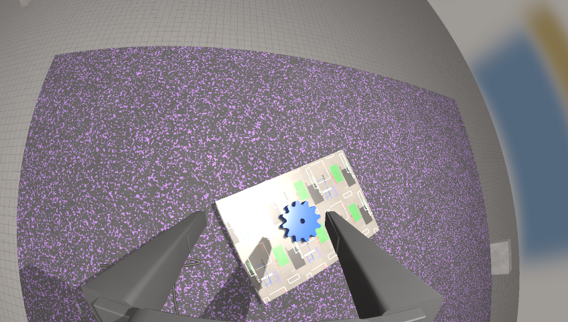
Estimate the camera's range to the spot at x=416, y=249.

Approx. 33.6 centimeters.

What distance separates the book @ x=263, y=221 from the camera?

Approx. 25.6 centimeters.

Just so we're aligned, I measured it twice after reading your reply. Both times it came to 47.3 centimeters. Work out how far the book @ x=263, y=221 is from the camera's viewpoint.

47.3 centimeters.

